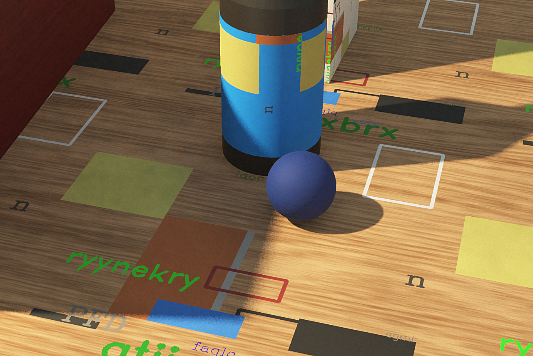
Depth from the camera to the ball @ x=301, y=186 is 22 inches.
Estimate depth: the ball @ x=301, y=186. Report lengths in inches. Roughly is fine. 22 inches
